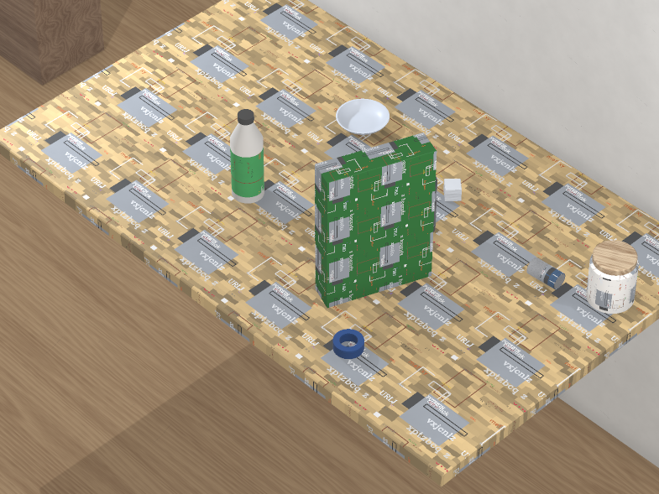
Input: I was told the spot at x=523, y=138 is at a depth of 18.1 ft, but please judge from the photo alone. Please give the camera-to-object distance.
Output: 14.5 ft
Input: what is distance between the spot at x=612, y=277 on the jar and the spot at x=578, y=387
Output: 2.4 ft
